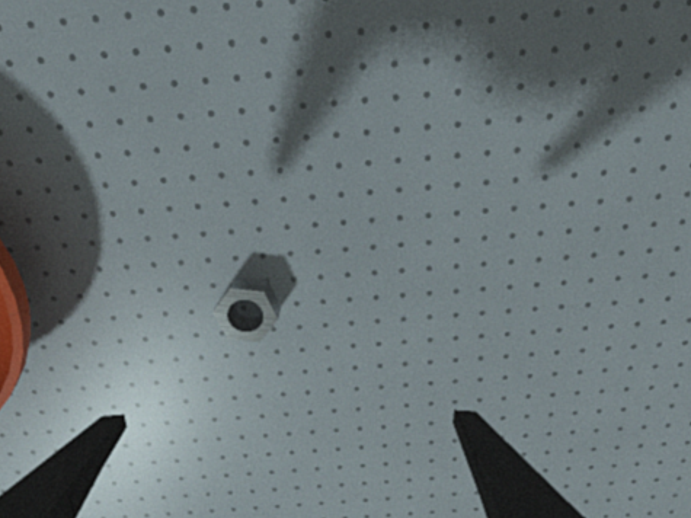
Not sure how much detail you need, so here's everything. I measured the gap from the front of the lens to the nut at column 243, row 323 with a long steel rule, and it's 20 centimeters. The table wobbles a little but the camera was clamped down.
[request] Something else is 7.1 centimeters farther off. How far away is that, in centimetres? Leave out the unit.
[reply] 27.1
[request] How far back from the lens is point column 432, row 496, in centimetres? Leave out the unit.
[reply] 24.7
